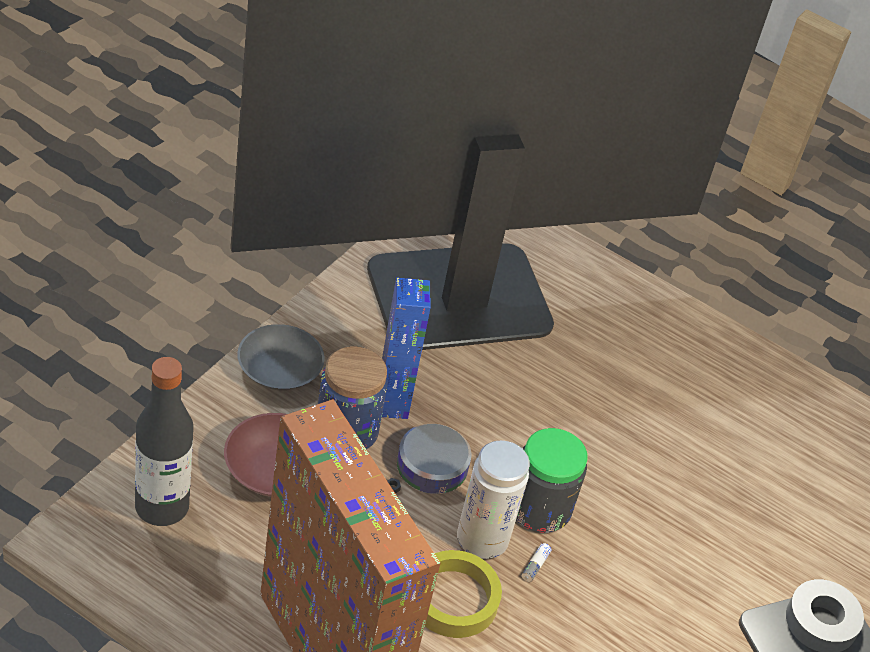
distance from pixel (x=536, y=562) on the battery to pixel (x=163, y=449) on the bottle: 44 cm
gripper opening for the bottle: 6 cm
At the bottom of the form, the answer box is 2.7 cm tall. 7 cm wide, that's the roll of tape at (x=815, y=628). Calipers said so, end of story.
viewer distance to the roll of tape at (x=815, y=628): 156 cm
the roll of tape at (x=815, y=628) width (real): 7 cm
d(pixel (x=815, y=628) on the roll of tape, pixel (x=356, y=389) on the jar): 66 cm
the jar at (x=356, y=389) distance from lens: 197 cm
